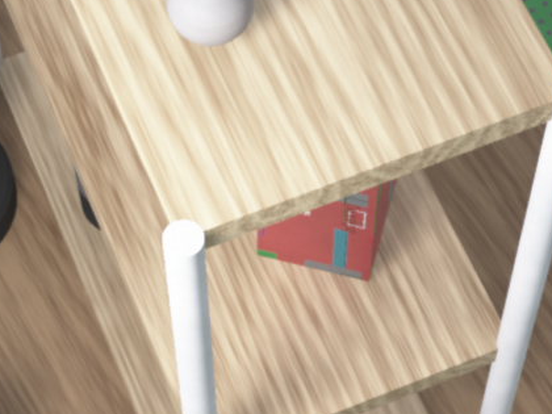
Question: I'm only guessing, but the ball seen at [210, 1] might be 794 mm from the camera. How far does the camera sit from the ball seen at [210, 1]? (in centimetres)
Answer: 87.5 cm

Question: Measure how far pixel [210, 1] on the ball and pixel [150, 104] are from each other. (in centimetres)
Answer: 5.5 cm

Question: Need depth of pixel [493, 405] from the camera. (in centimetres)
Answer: 119.9 cm

